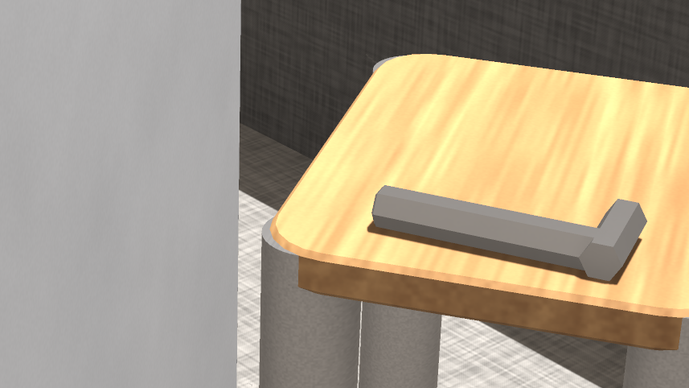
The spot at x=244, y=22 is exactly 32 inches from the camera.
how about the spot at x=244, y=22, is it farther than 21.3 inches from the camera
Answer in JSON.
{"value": true}
